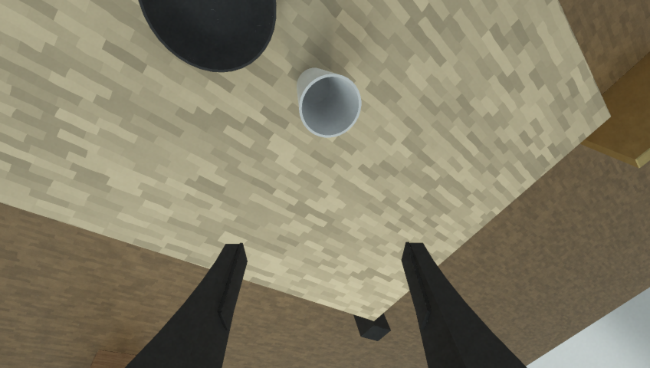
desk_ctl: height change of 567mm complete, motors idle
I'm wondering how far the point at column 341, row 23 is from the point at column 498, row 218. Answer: Approx. 1886mm.
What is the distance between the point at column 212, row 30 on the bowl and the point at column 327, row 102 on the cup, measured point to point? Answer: Approx. 170mm.
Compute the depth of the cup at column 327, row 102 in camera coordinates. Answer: Approx. 404mm.
